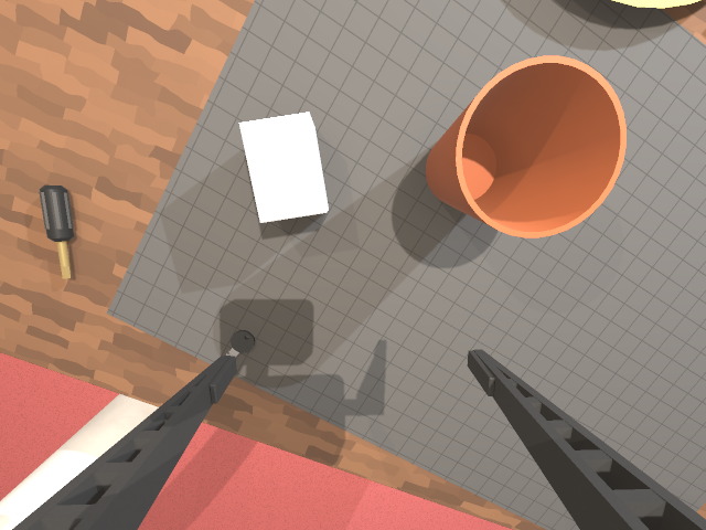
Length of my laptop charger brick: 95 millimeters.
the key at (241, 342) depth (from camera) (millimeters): 286
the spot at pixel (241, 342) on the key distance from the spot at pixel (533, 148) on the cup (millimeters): 270
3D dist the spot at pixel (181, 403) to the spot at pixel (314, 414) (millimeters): 221
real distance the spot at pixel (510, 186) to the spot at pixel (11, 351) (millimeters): 433
